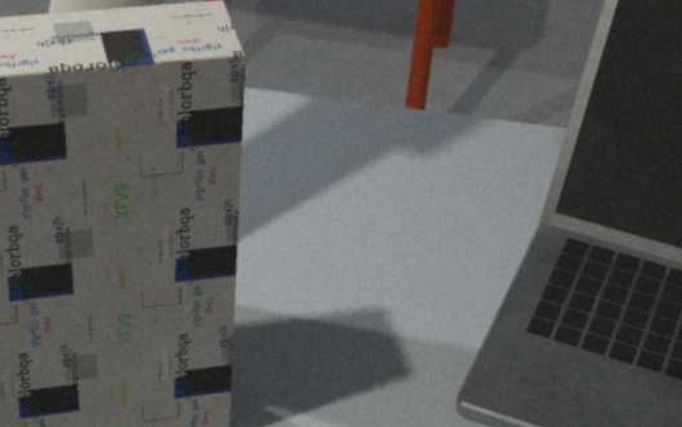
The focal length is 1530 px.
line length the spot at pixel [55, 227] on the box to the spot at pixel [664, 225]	19.2 inches.
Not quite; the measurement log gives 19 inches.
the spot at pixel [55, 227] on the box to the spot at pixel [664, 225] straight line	19 inches.
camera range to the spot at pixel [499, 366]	39.5 inches.
